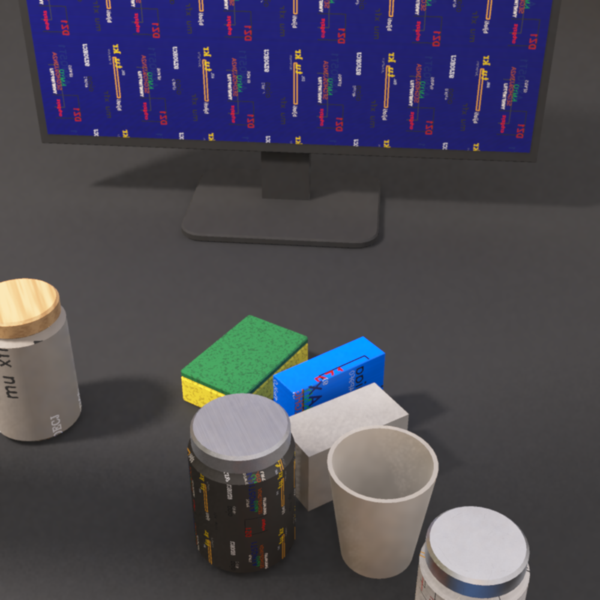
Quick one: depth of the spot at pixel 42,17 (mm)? 980 mm
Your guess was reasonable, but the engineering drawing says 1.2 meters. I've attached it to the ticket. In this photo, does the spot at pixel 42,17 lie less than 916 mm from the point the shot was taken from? No
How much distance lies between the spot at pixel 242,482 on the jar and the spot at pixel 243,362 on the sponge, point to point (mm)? 256 mm
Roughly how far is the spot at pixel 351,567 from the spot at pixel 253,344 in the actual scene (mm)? 286 mm
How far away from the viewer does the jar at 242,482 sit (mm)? 720 mm
